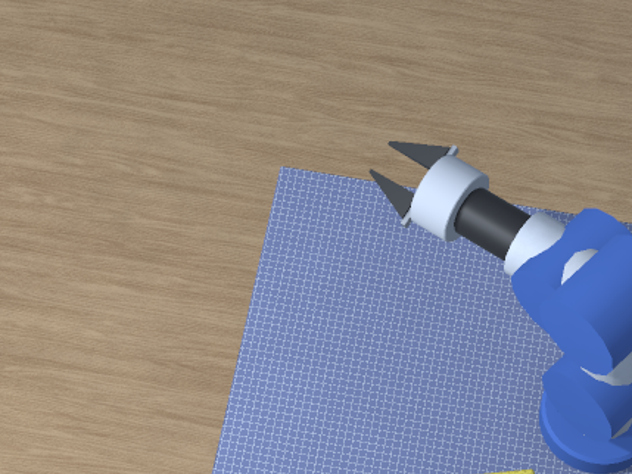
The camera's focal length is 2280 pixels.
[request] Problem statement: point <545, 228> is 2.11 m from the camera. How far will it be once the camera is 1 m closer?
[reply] 1.11 m
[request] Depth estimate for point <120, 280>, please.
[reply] 3.05 m
